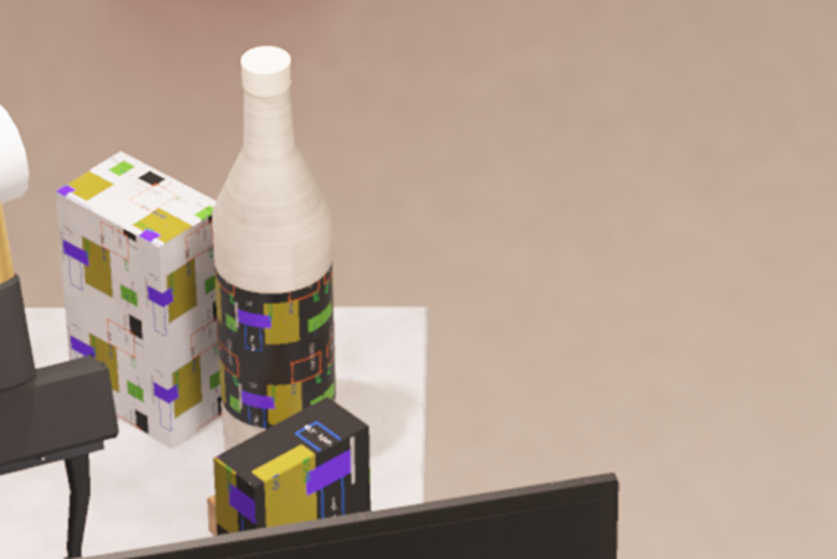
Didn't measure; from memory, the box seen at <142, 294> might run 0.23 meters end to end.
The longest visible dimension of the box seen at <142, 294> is 0.18 meters.
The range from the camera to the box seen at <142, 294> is 2.73 meters.
